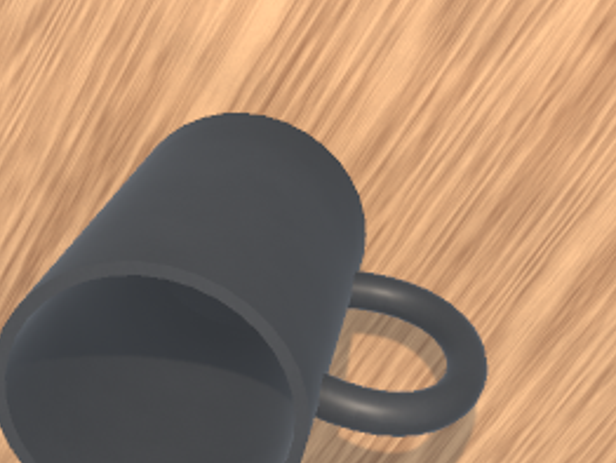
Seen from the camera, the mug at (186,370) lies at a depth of 12.6in.
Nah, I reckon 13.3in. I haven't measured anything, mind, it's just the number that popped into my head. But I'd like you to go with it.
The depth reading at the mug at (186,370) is 12.6in.
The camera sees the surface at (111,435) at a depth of 11.1in.
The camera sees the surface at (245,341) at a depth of 13.3in.
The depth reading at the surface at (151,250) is 9.5in.
